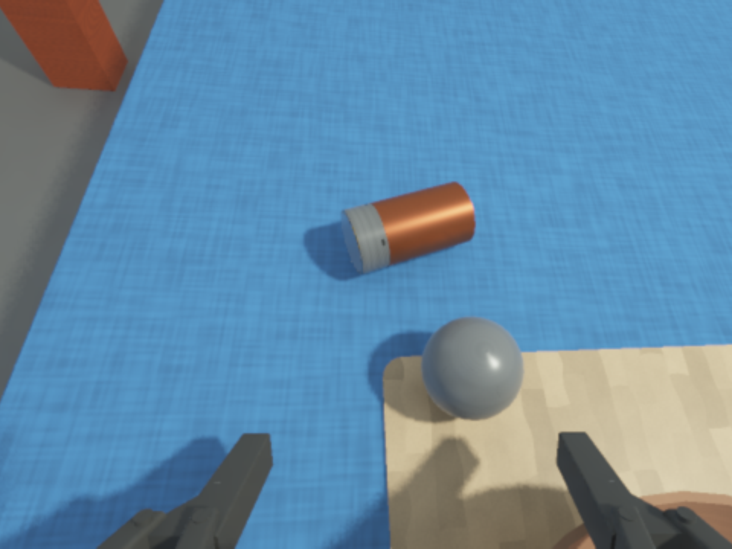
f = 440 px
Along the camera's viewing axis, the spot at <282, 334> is 211 mm out.
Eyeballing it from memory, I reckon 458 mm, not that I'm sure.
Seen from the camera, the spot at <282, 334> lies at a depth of 211 mm.
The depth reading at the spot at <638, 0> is 373 mm.
